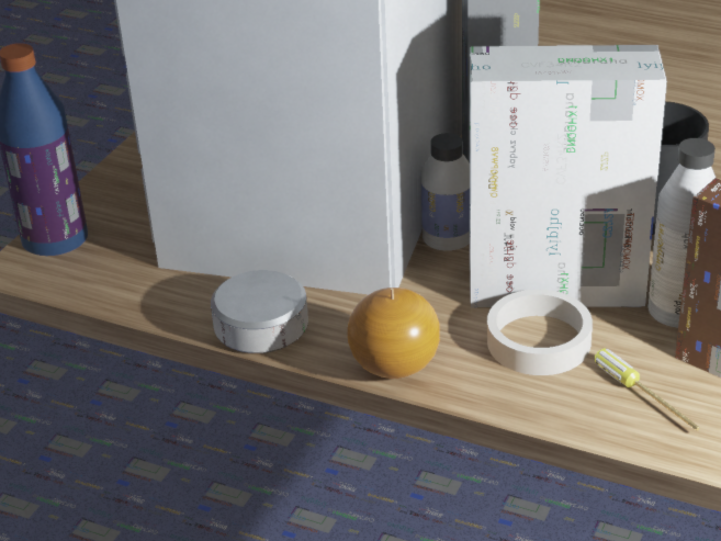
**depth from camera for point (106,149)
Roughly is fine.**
3.4m

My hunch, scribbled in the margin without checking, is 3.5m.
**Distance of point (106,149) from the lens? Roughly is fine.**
3.4m

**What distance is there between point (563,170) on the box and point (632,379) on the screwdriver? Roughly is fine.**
0.2m

